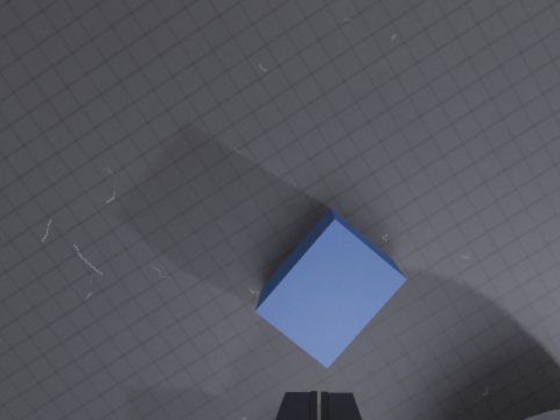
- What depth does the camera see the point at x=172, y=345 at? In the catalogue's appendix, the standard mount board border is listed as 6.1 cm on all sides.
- Roughly 31.1 cm.
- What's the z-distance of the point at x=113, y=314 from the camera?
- Roughly 31 cm.
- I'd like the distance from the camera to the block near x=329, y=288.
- Roughly 25.9 cm.
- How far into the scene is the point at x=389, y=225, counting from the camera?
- Roughly 29.3 cm.
